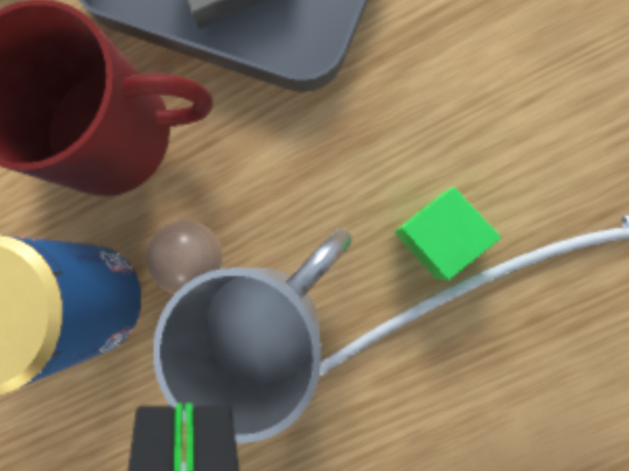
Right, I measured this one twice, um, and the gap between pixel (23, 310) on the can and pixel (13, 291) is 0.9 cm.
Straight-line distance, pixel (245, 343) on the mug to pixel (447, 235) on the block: 12.5 cm.
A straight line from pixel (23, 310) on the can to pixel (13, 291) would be 0.9 cm long.
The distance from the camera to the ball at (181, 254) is 30.6 cm.
